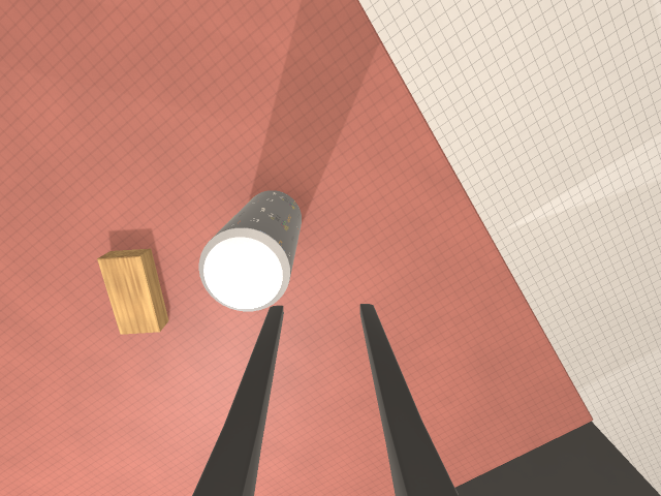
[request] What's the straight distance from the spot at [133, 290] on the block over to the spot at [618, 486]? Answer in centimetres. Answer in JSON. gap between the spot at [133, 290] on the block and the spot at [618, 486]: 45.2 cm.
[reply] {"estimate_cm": 45.2}
